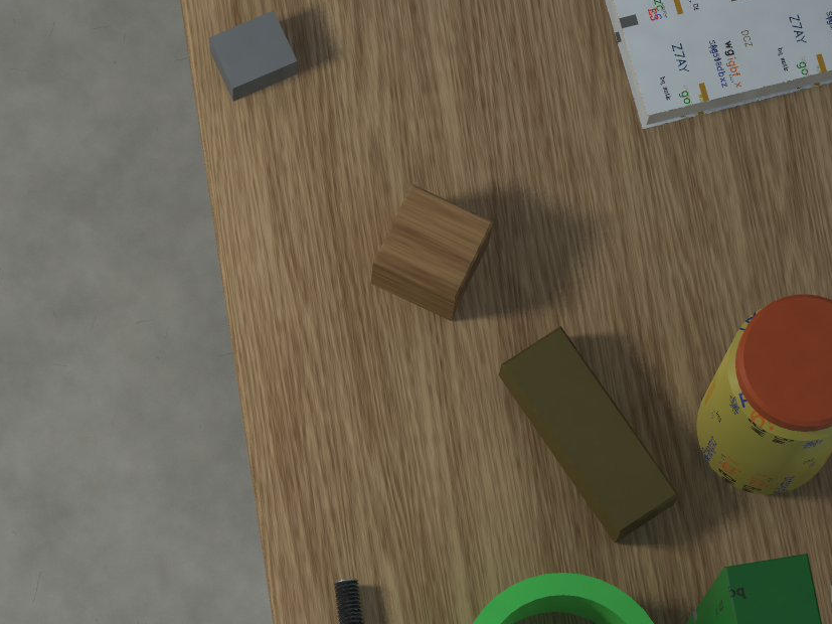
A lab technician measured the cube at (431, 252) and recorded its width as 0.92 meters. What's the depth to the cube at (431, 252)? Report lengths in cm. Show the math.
0.92 meters can't be right, so I'll go by the picture.
Actual size ≈ 4.5 cm
Endpoints: (388, 232), (474, 272)
Size in pixels = √((474 - 388)² + (272 - 232)²) = 95 px
Focal length ≈ 3810 px
Depth = focal length · actual size / size in pixels = 3810 · 4.5 / 95 = 180.5 cm
